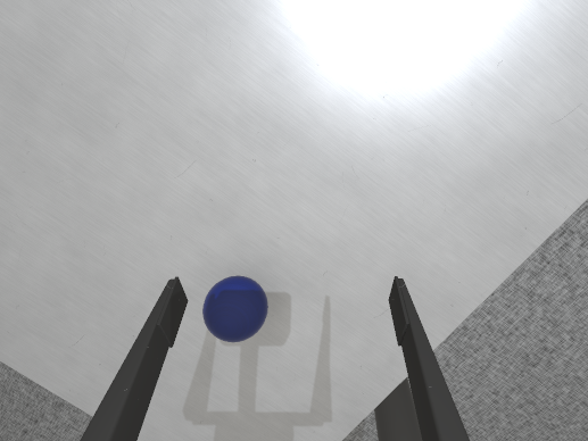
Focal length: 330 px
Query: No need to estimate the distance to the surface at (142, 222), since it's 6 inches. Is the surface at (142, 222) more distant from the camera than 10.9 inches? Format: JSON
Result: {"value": false}
